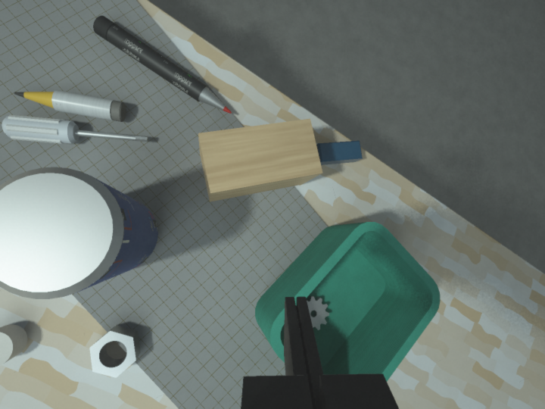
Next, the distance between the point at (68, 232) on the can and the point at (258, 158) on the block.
14 centimetres

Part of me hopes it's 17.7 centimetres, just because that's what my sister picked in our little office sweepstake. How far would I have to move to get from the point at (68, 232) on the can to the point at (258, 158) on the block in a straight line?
14 centimetres

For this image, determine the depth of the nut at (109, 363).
23.9 centimetres

